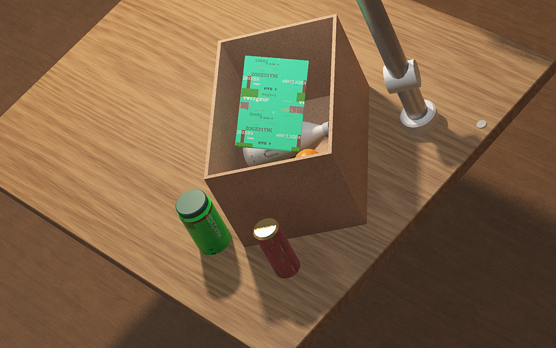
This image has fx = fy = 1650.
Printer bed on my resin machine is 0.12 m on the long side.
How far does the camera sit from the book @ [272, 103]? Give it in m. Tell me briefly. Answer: The camera is 3.31 m from the book @ [272, 103].
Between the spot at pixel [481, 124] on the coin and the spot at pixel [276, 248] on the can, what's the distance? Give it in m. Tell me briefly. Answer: Somewhere around 0.5 m.
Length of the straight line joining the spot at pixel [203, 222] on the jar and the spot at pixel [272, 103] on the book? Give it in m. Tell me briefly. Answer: I'd say 0.27 m.
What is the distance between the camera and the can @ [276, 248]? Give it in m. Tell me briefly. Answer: I'd estimate 3.18 m.
